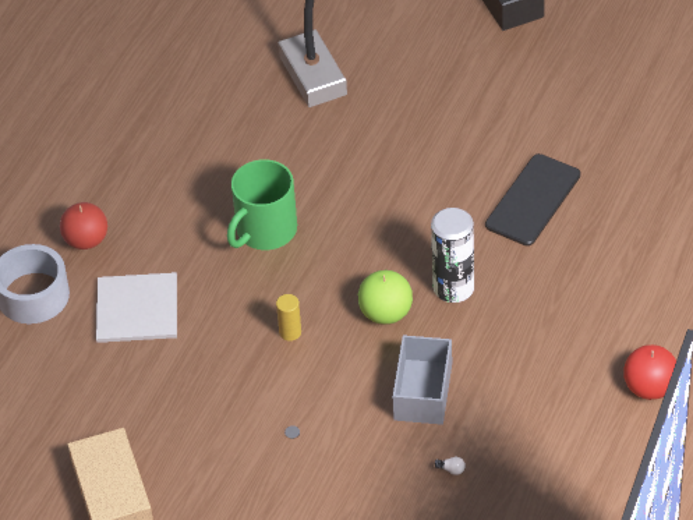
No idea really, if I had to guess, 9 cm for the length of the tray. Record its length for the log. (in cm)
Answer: 11 cm
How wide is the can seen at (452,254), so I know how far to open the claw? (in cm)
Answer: 5 cm
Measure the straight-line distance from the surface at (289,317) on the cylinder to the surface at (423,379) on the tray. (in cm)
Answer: 19 cm
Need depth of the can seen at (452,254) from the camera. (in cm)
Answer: 342 cm
